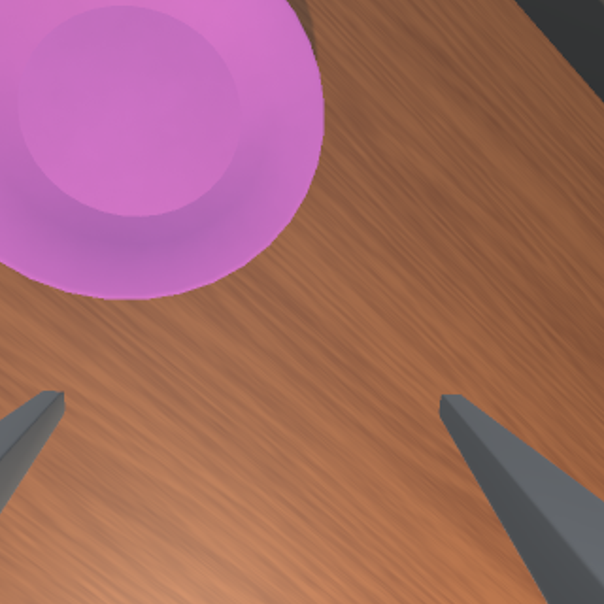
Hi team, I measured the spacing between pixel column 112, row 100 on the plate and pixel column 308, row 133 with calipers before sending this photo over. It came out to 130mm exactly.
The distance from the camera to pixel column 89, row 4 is 278mm.
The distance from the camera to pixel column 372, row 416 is 362mm.
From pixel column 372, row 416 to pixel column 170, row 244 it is 190mm.
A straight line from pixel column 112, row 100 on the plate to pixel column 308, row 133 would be 130mm long.
